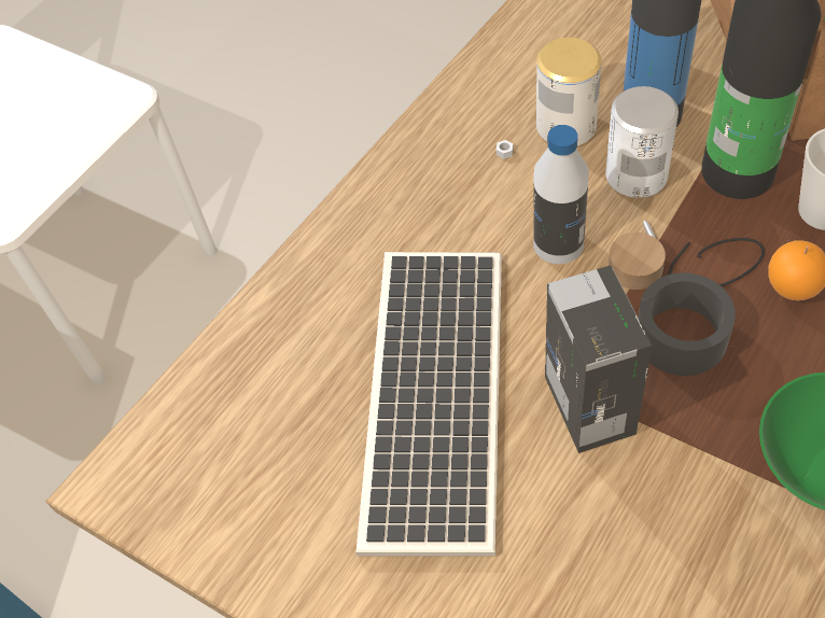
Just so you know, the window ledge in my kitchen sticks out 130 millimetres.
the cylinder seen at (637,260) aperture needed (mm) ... 60
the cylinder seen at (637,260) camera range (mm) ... 1145
